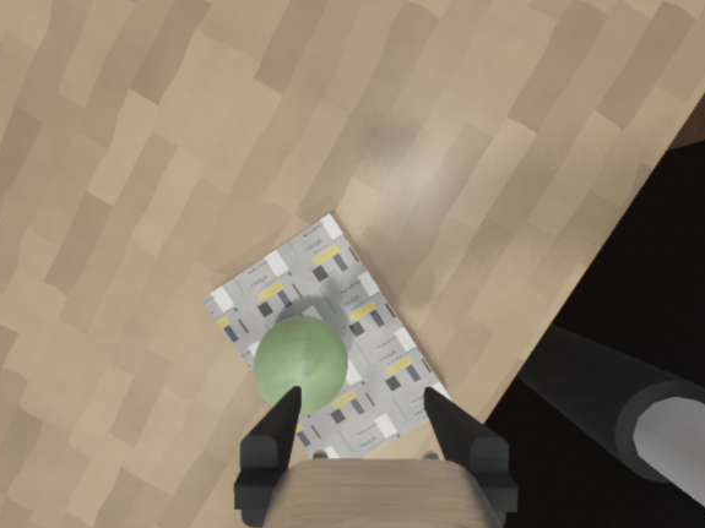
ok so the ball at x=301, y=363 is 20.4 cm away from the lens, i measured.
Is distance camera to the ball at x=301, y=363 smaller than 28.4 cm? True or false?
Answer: True
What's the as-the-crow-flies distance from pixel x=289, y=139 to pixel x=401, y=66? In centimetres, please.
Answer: 13.4 cm
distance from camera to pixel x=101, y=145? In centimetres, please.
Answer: 28.9 cm from the camera.
